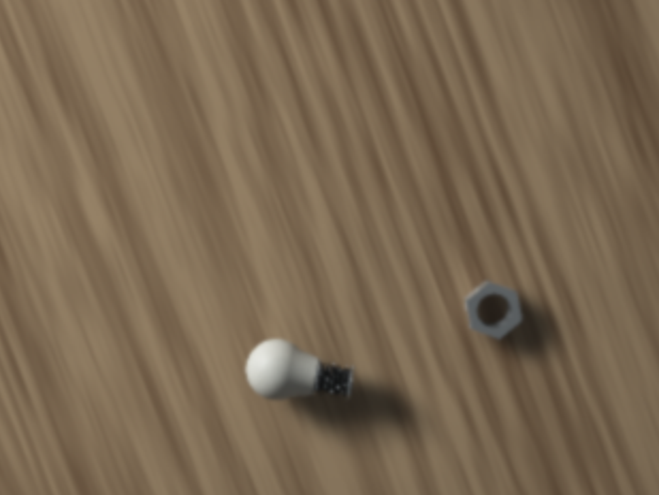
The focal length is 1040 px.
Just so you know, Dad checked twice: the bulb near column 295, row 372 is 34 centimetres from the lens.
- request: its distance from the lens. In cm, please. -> 34 centimetres
